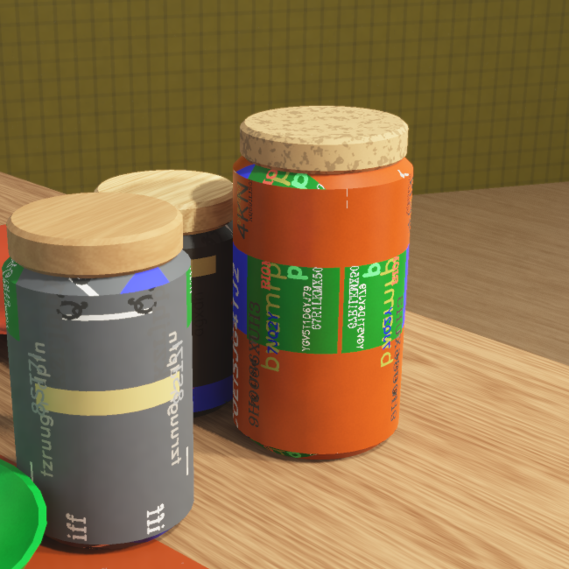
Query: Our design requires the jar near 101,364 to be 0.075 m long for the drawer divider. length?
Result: 0.143 m
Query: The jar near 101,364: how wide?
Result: 0.071 m
